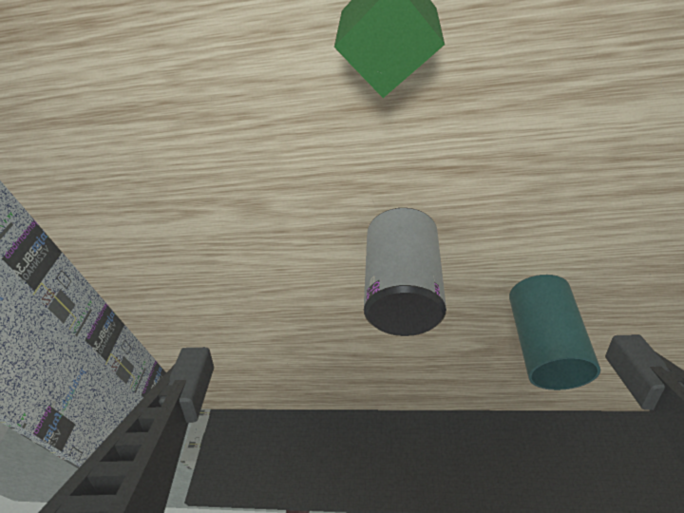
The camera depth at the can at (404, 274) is 37.8 centimetres.
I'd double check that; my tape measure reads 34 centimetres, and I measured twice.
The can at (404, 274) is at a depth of 34 centimetres.
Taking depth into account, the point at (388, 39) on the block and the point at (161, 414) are 22.3 centimetres apart.
